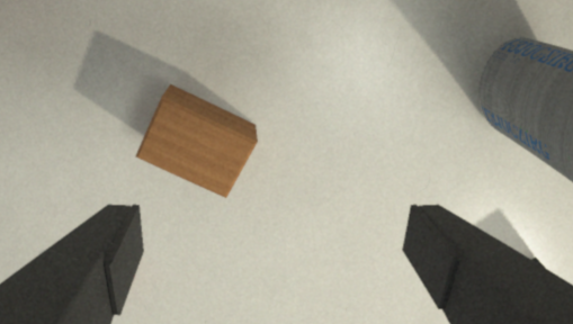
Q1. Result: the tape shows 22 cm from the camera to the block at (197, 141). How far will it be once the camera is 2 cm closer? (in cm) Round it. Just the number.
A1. 20

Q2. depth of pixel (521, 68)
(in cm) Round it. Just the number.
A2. 21

